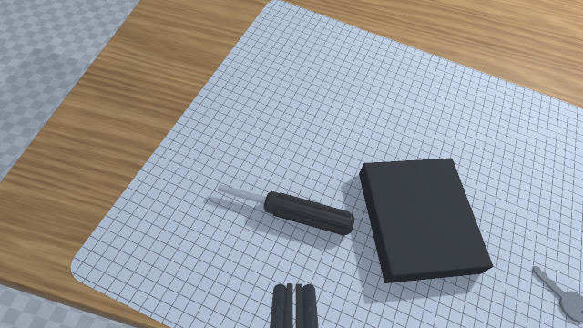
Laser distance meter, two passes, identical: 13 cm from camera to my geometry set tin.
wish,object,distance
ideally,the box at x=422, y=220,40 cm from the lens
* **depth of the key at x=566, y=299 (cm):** 35
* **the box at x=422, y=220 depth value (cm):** 35
